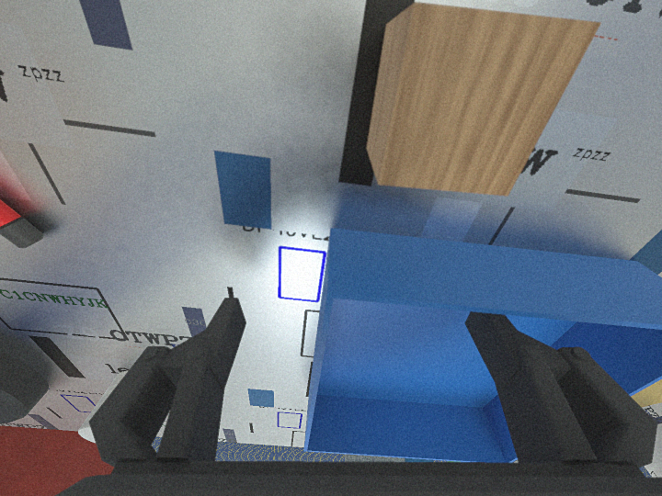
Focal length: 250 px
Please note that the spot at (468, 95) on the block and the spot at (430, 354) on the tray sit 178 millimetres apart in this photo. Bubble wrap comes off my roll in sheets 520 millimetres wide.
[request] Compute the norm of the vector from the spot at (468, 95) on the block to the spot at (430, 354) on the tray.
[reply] 178 millimetres.
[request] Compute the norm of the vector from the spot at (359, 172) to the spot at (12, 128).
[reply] 146 millimetres.
